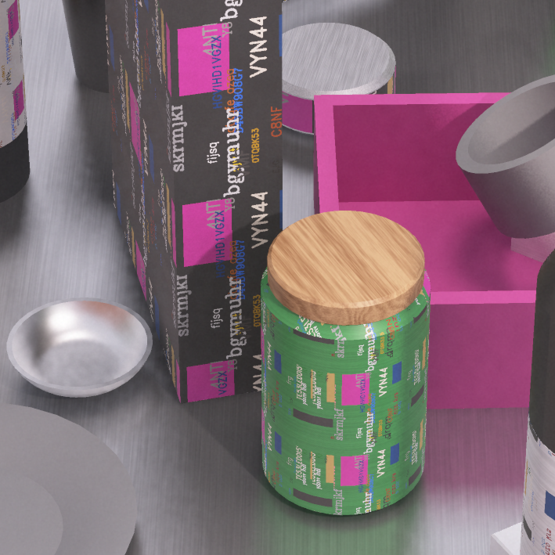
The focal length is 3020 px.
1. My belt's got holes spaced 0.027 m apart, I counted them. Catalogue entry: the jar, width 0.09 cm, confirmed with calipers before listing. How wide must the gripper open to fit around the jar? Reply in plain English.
About 0.09 m, going by the photo. Is 0.09 cm a typo?
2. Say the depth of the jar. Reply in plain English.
Its depth is about 1.54 m.
